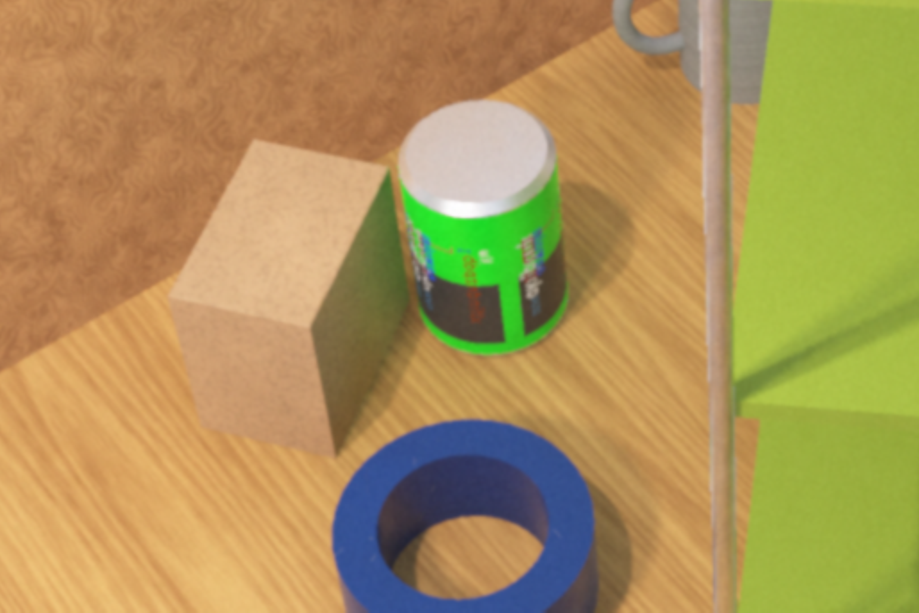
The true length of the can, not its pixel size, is 12.5 centimetres.
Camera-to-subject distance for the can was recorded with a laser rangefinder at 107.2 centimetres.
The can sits 107.2 centimetres from the camera.
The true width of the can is 6.5 centimetres.
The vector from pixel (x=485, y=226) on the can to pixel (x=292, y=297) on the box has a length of 8.6 centimetres.
